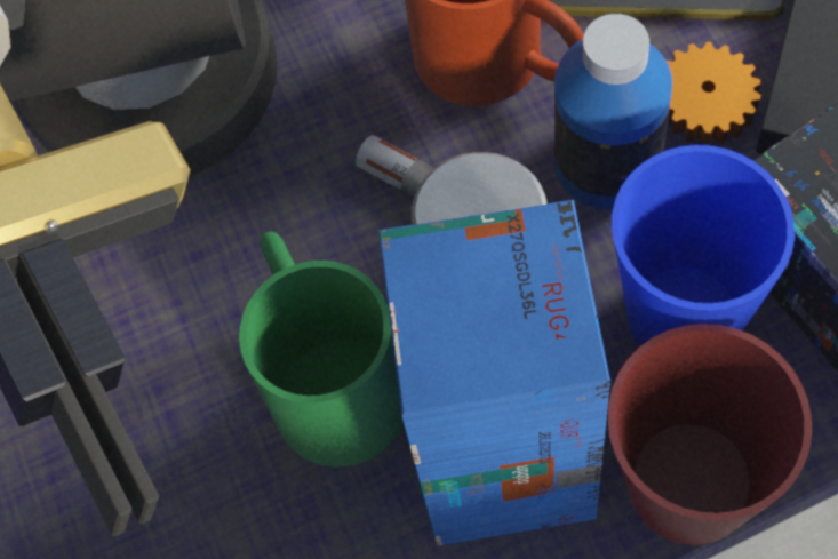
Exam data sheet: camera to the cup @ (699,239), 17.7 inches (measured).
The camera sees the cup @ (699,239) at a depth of 17.7 inches.
